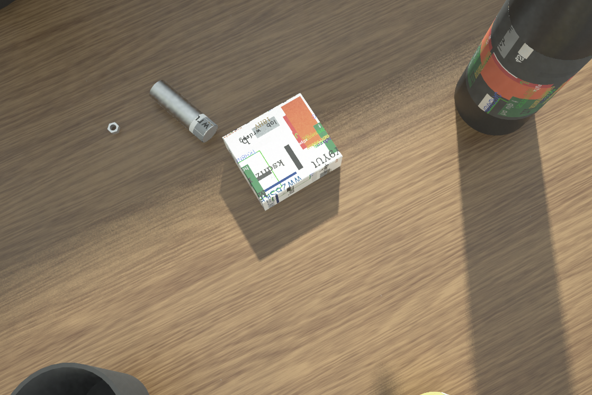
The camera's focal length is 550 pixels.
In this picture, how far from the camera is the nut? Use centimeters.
53.1 cm

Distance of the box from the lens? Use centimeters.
49.6 cm

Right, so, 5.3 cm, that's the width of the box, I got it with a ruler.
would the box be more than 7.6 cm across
no

